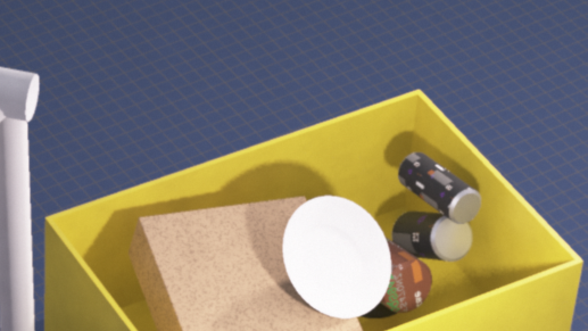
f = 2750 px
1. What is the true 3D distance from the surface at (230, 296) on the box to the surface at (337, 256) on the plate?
0.5ft
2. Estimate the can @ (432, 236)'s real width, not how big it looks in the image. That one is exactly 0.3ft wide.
0.3ft
